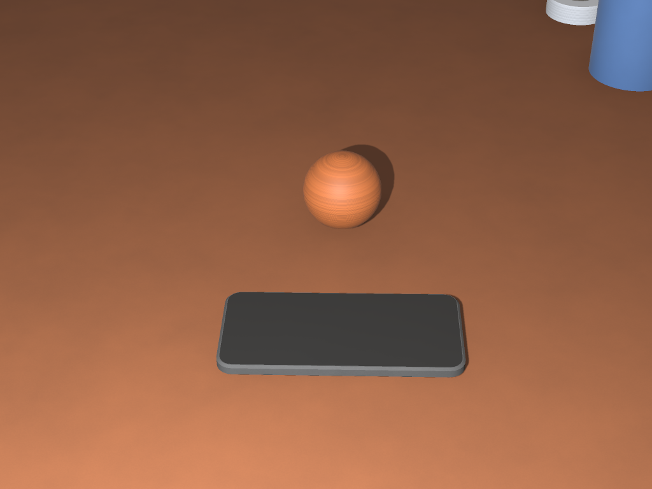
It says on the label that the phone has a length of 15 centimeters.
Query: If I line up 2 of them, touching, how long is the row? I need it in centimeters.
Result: 30 centimeters.
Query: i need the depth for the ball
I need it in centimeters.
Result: Around 74.9 centimeters.
